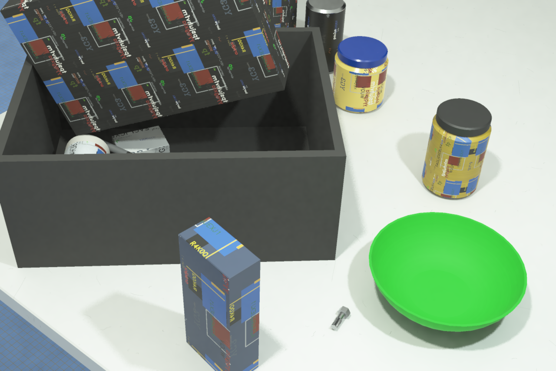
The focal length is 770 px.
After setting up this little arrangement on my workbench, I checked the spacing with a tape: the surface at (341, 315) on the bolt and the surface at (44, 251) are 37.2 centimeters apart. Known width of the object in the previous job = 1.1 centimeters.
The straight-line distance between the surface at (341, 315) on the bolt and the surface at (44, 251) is 37.2 centimeters.
